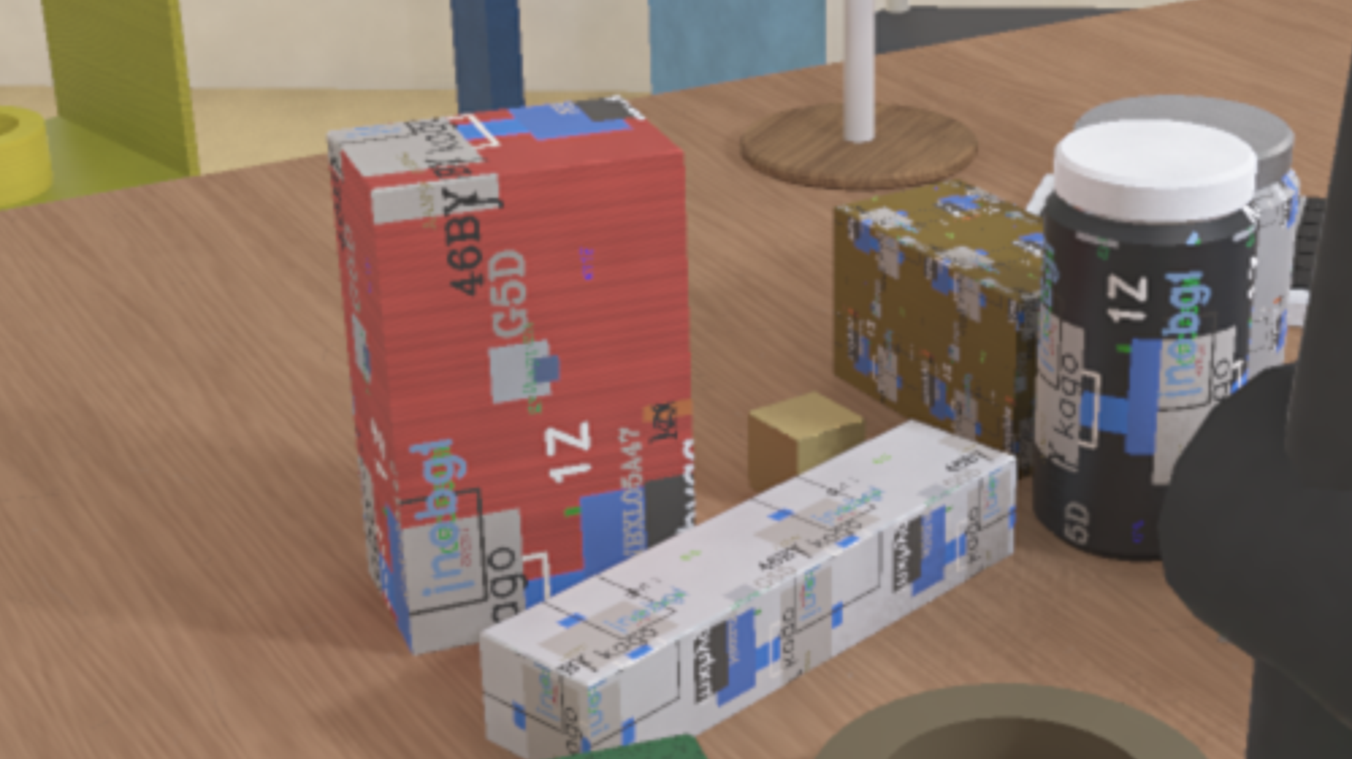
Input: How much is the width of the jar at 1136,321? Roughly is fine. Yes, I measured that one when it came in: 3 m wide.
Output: Roughly 3 inches. The 3 m figure must have the wrong number or unit.
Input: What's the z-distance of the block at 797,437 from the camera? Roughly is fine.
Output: 33 inches
